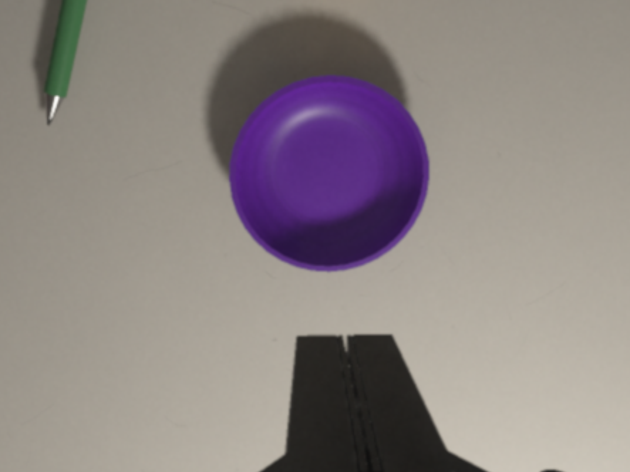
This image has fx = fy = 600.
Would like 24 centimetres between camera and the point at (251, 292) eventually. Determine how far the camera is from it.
Close to 33.1 centimetres.
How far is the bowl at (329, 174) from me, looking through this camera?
The camera is 30.8 centimetres from the bowl at (329, 174).
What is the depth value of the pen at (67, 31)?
It's 27.4 centimetres away.
